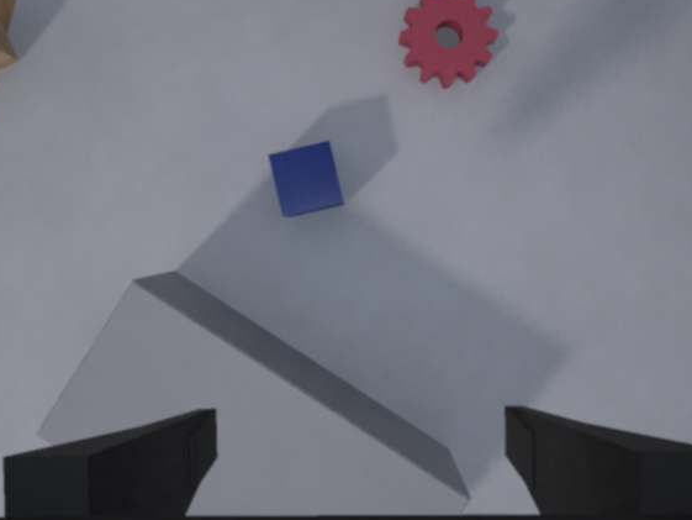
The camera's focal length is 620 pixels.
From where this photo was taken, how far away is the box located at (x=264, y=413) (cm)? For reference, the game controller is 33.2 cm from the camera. 21.9 centimeters
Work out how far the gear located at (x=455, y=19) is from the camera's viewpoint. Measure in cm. 25.5 centimeters
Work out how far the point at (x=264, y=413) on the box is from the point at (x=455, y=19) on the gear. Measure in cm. 17.5 centimeters
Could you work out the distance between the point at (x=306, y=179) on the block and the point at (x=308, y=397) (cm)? 8.4 centimeters
